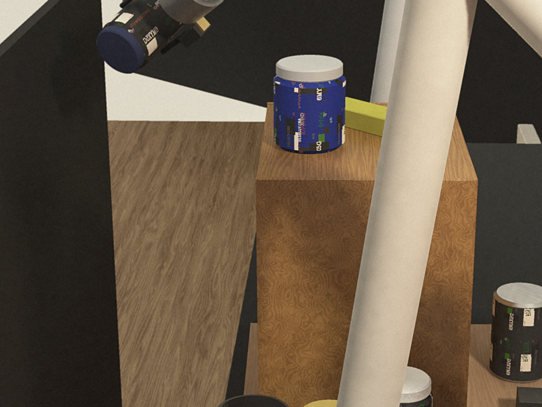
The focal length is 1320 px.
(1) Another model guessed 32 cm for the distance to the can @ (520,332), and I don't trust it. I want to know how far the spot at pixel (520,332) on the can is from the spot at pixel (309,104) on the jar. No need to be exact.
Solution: 41 cm
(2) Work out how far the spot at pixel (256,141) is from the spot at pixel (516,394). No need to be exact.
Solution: 430 cm
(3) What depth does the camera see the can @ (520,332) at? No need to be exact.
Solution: 164 cm
